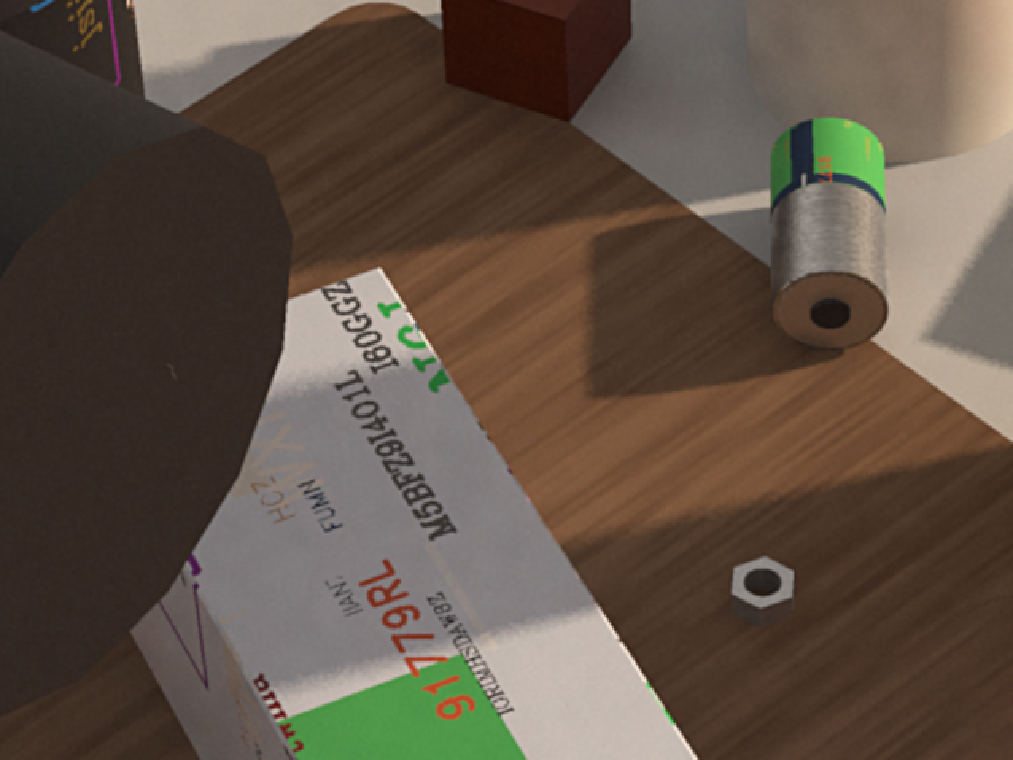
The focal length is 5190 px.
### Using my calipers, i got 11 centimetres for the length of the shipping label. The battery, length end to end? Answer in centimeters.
approximately 5.5 centimetres

